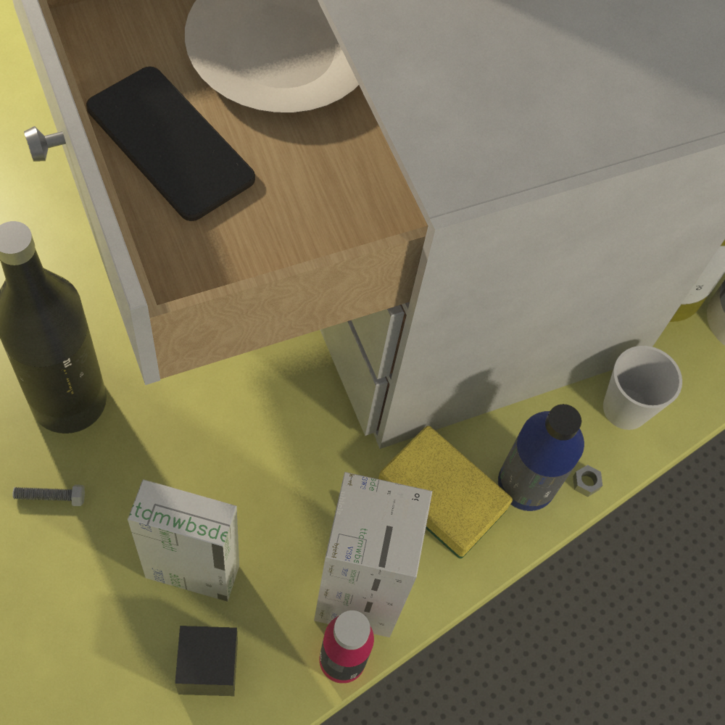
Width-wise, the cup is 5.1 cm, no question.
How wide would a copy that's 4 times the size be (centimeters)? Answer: 20.4 cm.
